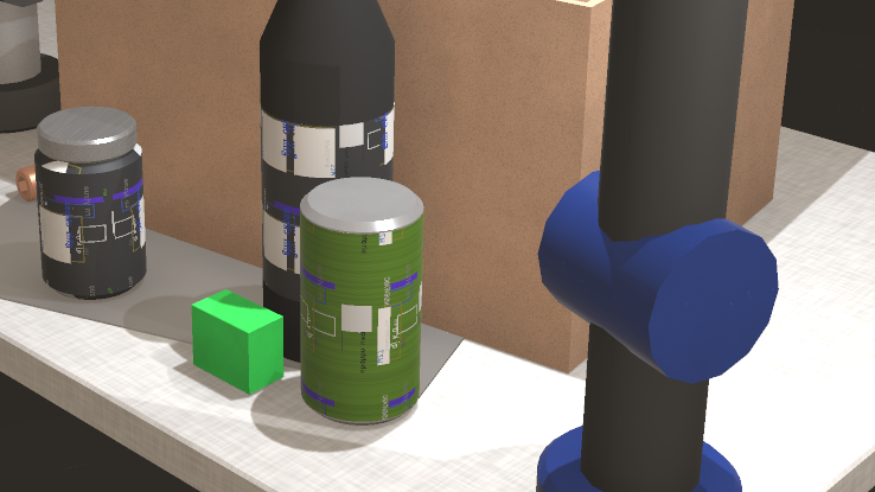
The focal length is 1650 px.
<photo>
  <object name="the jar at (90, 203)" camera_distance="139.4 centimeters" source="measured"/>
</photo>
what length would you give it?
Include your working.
Distance from the camera ≈ 139.4 cm (from the question)
Edges: (86, 106), (94, 298)
Size in pixels = √((94 - 86)² + (298 - 106)²) = 192 px
Real size = distance from the camera × size in pixels / focal length = 139.4 × 192 / 1650 = 16.2 cm
